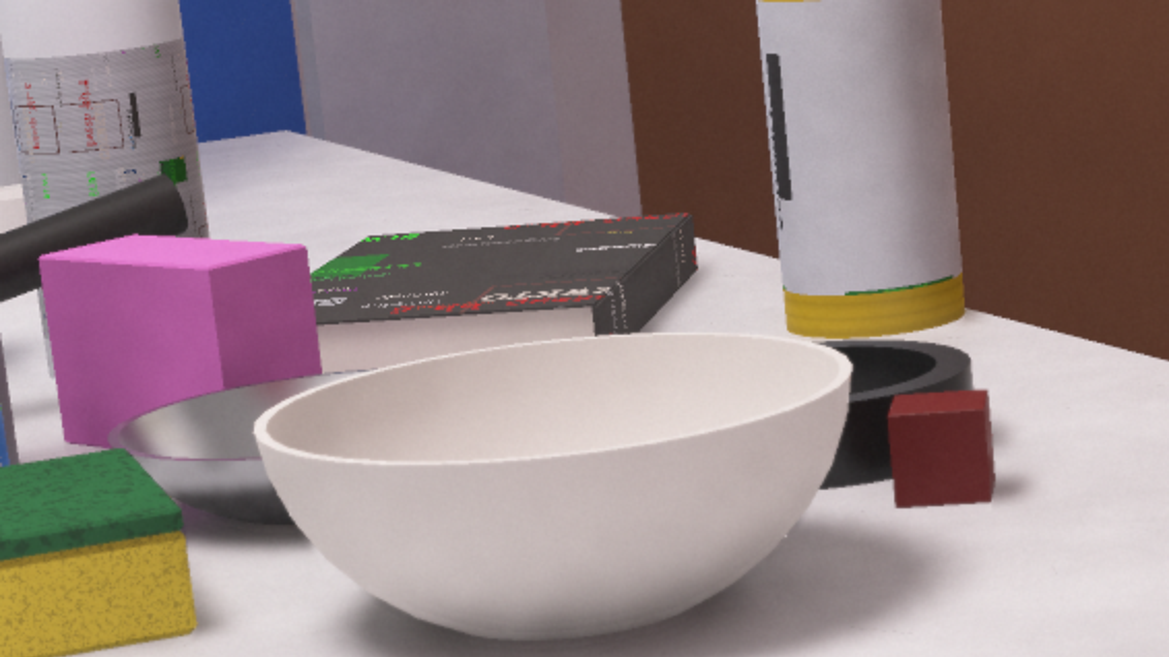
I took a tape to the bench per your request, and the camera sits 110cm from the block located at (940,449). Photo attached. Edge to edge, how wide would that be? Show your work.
Distance from the camera = 110.0 cm (as stated)
Endpoints: (890, 452), (993, 445)
Size in pixels = √((993 - 890)² + (452 - 445)²) = 103 px
Focal length ≈ 3390 px
Real size = distance from the camera × size in pixels / focal length = 110.0 × 103 / 3390 = 3.3 cm
